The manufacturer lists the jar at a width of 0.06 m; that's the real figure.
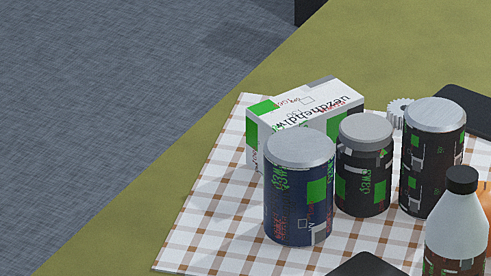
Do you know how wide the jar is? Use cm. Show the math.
Real span = 6.0 cm (your figure)
No estimate is needed, so the answer is 6.0 cm.
